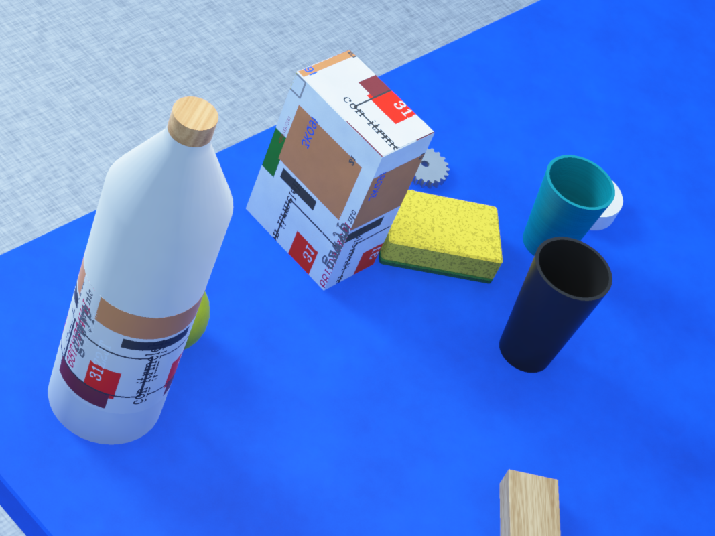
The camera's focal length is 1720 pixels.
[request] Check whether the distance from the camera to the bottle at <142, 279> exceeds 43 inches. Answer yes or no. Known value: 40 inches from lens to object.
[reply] No.
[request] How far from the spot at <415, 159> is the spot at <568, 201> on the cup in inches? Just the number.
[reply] 6
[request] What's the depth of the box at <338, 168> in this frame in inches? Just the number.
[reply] 48
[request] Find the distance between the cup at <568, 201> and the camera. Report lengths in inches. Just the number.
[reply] 52
